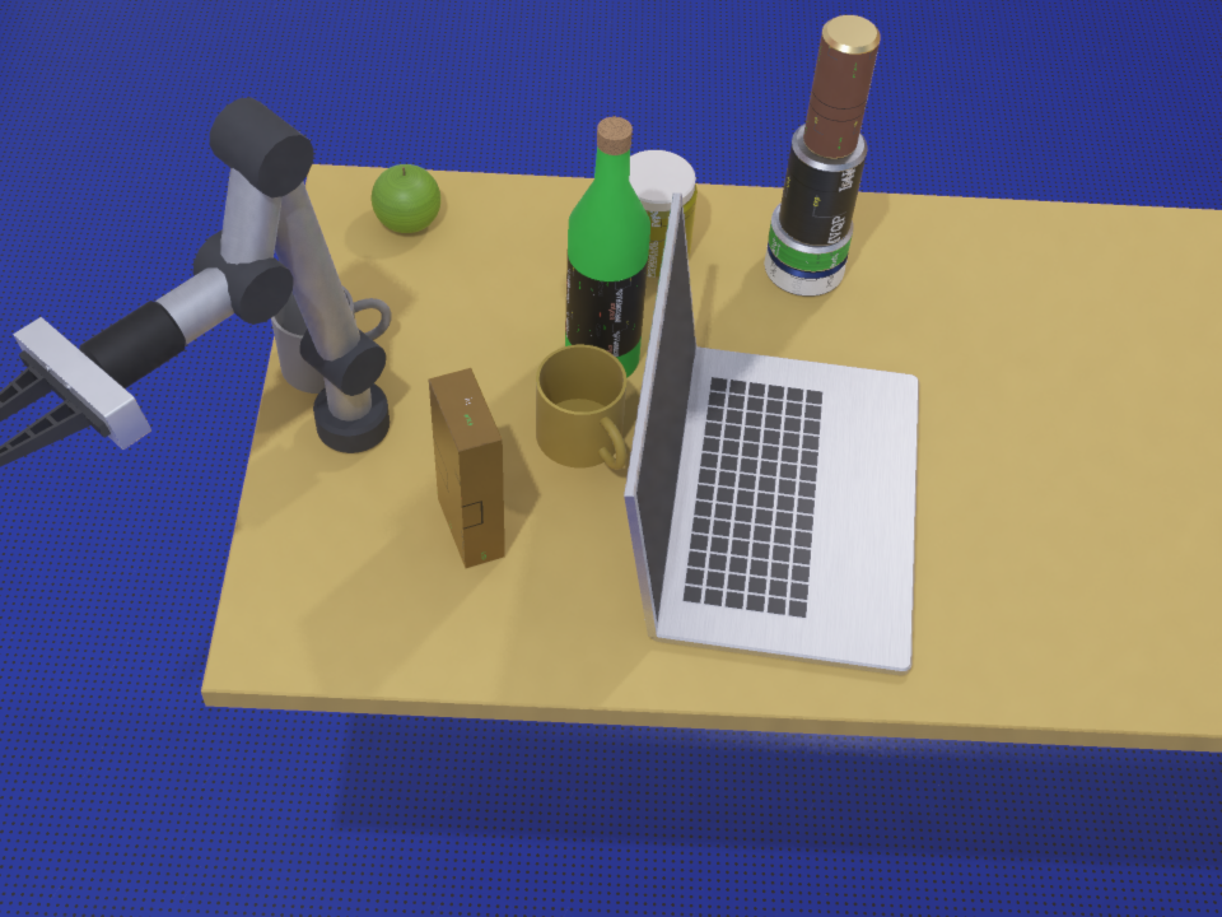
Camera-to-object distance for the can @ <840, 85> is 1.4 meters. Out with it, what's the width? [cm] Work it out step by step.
Distance from the camera ~ 140.0 cm (your figure)
Endpoints: (813, 81), (868, 92)
Span in the image = sqrt((868 - 813)**2 + (92 - 81)**2) = 56 px
Focal length ~ 1600 px
Actual span = distance from the camera * span in the image / focal length = 140.0 * 56 / 1600 = 4.9 cm
